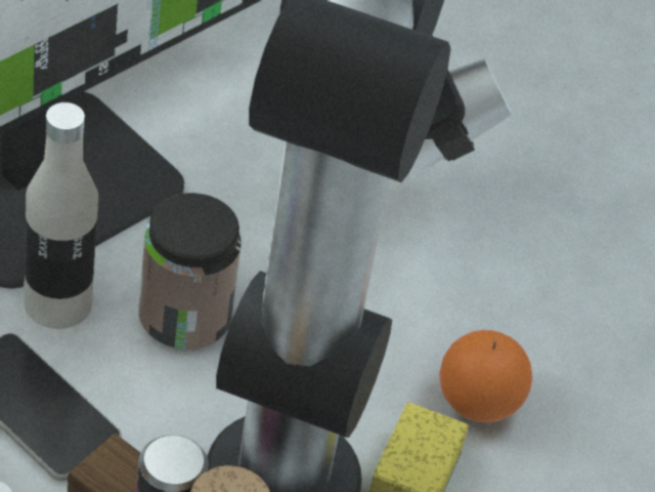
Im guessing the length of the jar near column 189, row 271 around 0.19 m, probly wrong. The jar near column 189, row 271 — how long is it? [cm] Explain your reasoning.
Distance from the camera ~ 183.7 cm
Edges: (179, 348), (198, 193)
Apparent size = sqrt((198 - 179)**2 + (348 - 193)**2) = 156 px
Focal length ~ 2130 px
Real size = distance from the camera * apparent size / focal length = 183.7 * 156 / 2130 = 13.5 cm
